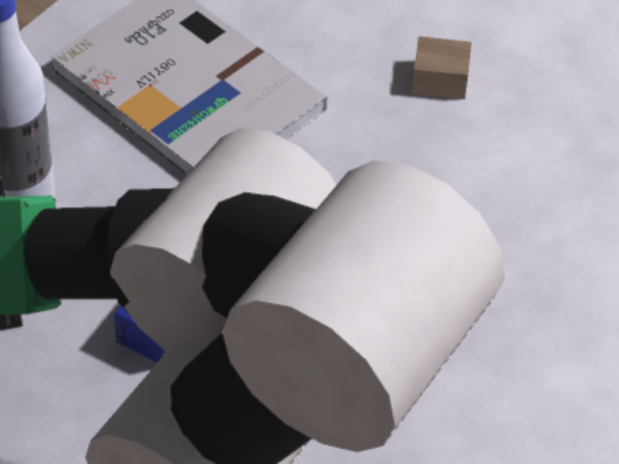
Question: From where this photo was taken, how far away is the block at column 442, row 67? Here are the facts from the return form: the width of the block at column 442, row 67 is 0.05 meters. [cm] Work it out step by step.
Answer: Actual span ≈ 5.0 cm (from the question)
Edges: (414, 64), (468, 70)
Span in the image = √((468 − 414)² + (70 − 64)²) = 54 px
Focal length ≈ 2070 px
Depth = focal length × actual span ÷ span in the image = 2070 × 5.0 ÷ 54 = 191.7 cm
